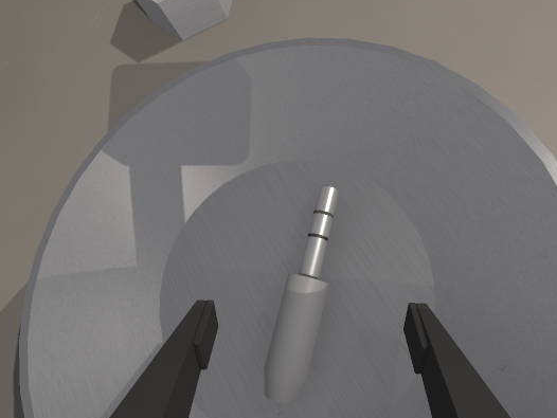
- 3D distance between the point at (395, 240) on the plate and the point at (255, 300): 48 mm
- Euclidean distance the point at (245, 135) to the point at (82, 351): 88 mm
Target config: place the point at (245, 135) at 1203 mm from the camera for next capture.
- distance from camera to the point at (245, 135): 134 mm
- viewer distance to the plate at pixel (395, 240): 114 mm
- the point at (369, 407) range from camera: 102 mm
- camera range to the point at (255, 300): 120 mm
